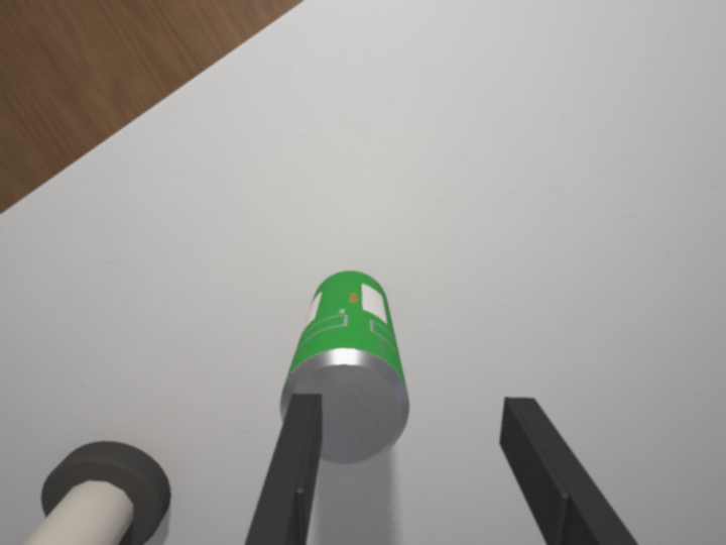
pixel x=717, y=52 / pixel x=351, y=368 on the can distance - 29.9 cm
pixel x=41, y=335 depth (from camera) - 29.8 cm
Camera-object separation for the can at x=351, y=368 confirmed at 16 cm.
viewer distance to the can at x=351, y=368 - 16 cm
